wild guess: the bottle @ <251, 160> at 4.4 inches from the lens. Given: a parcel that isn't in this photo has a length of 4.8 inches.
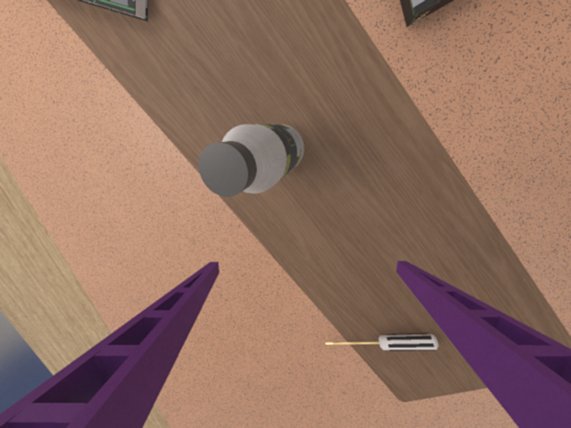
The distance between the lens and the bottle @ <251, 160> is 4.8 inches.
